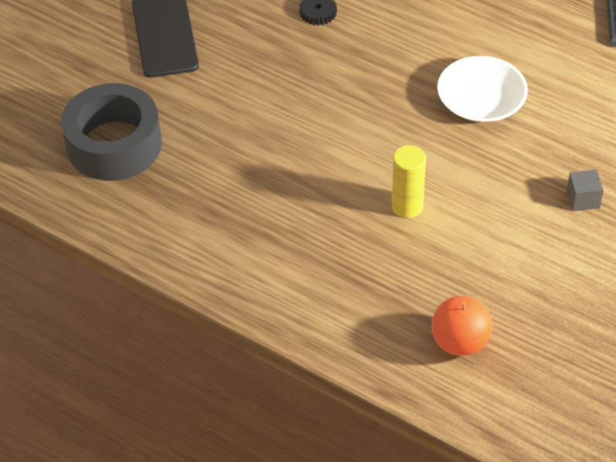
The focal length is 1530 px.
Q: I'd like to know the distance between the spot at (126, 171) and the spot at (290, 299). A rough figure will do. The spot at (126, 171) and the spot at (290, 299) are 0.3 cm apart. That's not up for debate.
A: It looks closer to 0.3 m, so I'd double-check that 0.3 cm.
